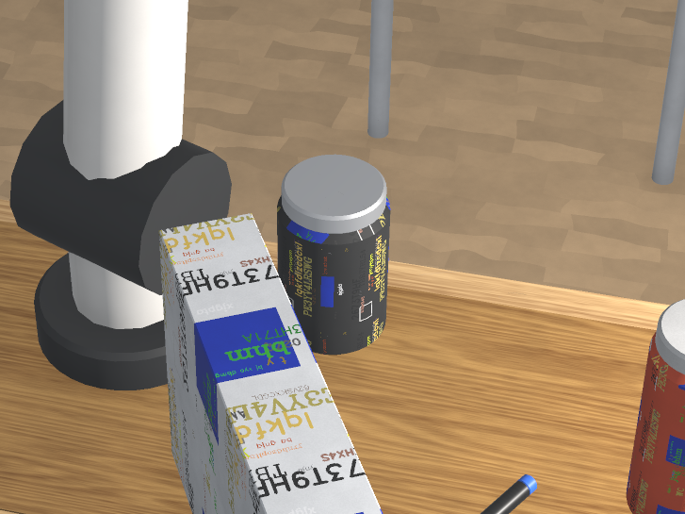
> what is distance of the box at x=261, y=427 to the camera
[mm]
That's 1022mm.
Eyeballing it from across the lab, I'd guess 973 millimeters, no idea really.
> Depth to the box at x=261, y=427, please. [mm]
Roughly 1022mm.
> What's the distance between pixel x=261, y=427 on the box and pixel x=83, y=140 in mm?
Roughly 284mm in a straight line.
